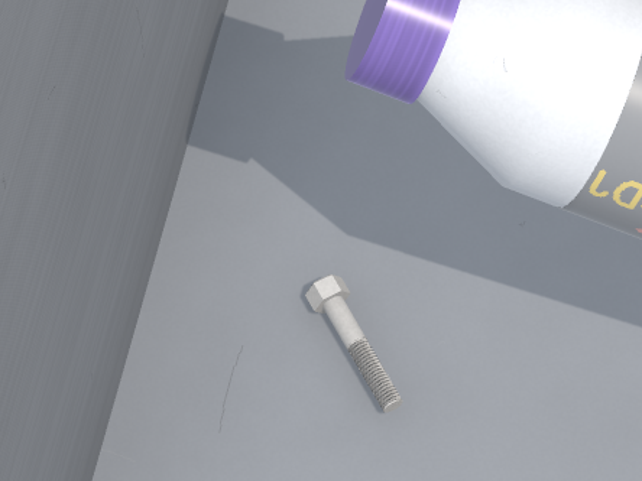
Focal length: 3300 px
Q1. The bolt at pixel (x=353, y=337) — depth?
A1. Around 0.72 meters.

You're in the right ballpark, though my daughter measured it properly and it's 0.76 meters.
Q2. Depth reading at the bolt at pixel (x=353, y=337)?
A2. It's 0.76 meters away.

